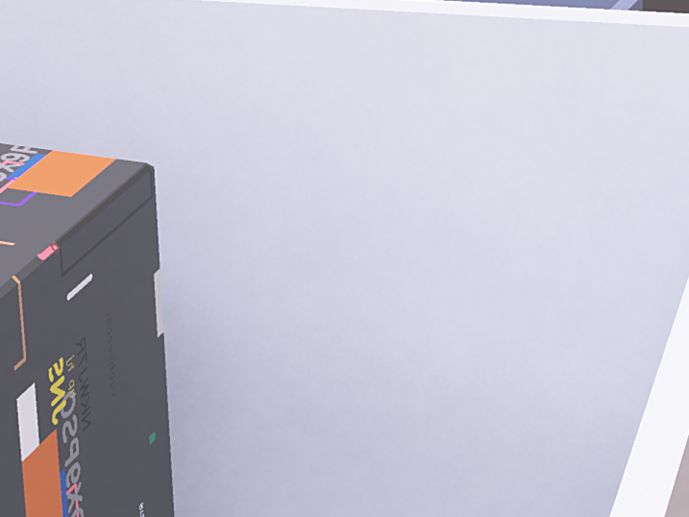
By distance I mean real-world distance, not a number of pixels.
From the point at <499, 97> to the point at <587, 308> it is 35 mm.
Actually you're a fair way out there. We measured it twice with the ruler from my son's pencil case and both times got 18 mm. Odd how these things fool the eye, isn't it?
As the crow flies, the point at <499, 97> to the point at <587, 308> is 18 mm.
